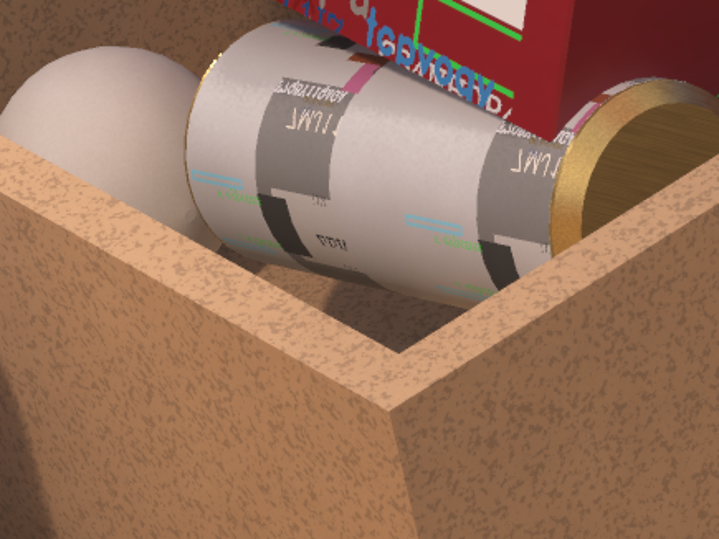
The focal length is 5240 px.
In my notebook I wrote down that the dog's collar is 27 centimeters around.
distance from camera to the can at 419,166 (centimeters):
105
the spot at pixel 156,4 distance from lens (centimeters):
124.6
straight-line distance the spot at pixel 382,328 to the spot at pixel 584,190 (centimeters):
15.9
